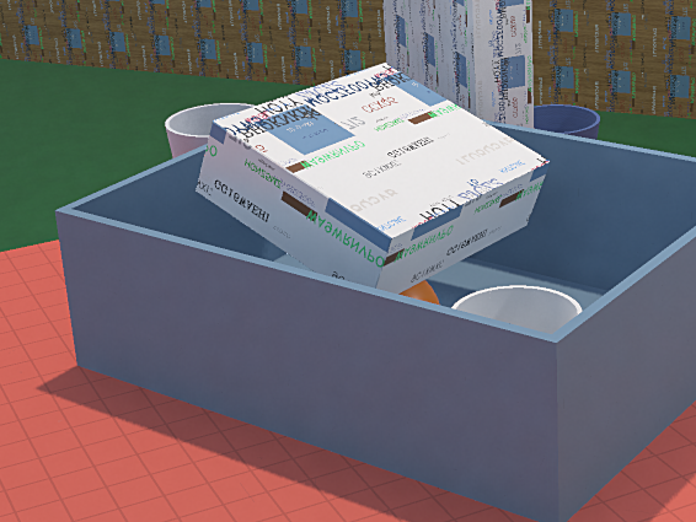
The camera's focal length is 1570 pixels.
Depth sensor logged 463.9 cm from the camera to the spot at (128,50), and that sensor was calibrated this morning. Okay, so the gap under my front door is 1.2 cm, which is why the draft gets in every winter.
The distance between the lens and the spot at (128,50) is 463.9 cm.
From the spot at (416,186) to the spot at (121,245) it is 20.1 cm.
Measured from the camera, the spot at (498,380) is 89.3 cm away.
